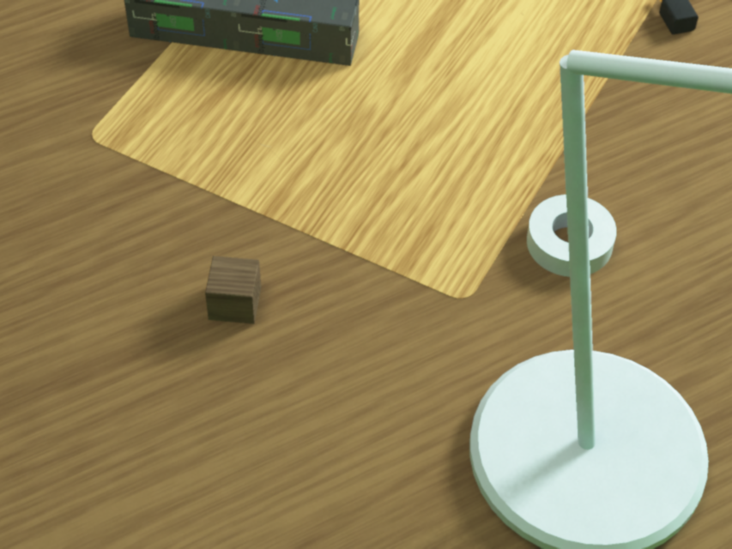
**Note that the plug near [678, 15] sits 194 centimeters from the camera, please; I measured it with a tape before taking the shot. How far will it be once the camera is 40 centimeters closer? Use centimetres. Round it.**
154 centimeters

